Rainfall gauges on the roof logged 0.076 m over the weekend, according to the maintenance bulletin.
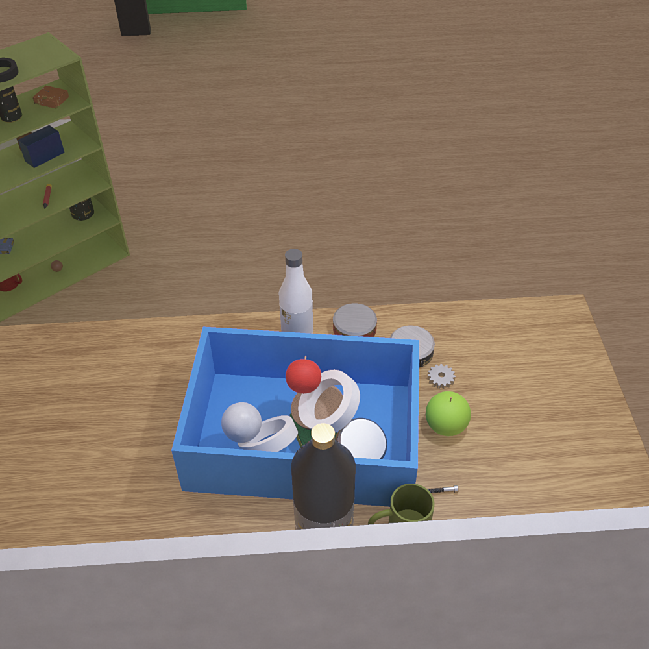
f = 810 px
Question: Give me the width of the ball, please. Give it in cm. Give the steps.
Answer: Depth ≈ 132.7 cm
Edges: (221, 422), (261, 422)
Span in the image = 261 - 221 = 40 px
Physical span = depth · span in the image / focal length = 132.7 · 40 / 810 = 6.6 cm
